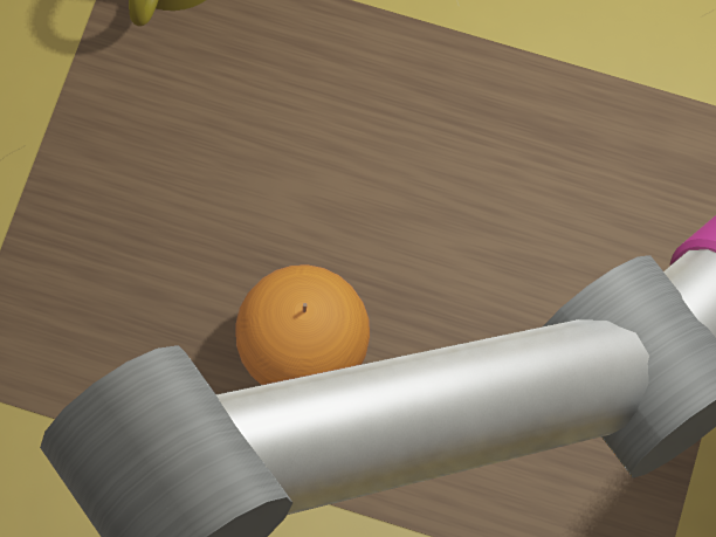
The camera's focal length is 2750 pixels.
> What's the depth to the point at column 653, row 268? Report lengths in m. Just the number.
1.4
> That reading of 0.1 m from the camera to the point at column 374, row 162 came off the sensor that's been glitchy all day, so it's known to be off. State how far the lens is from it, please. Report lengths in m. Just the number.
1.7
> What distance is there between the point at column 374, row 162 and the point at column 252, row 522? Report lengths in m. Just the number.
0.5
